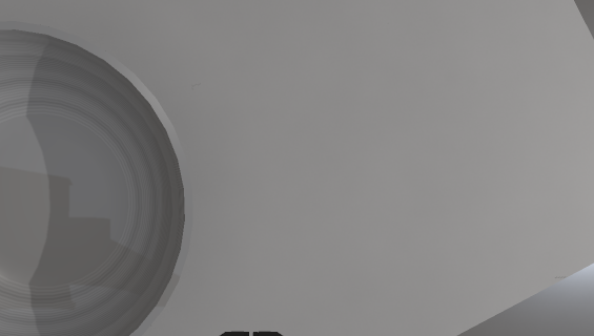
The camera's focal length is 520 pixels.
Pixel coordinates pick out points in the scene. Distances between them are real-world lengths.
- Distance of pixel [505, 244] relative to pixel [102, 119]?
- 17.7 centimetres.
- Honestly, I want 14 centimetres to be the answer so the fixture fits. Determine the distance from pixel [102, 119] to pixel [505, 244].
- 17.7 centimetres.
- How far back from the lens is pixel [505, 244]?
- 23 centimetres.
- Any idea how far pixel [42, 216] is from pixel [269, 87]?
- 11 centimetres.
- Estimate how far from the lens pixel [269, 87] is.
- 22.2 centimetres.
